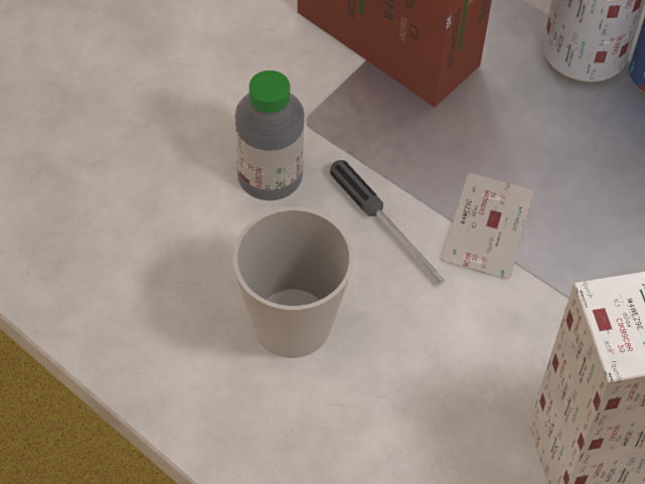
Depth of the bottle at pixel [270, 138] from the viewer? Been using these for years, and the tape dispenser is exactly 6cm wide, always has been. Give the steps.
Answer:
Physical size ≈ 5.0 cm
Endpoints: (235, 135), (303, 135)
Size in pixels = 303 - 235 = 68 px
Focal length ≈ 1370 px
Distance from the camera = focal length · physical size / size in pixels = 1370 · 5.0 / 68 = 100.7 cm
